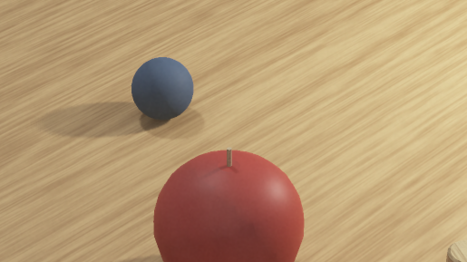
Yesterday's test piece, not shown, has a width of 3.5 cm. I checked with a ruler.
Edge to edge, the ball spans 3.9 cm.
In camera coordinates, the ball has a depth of 78 cm.
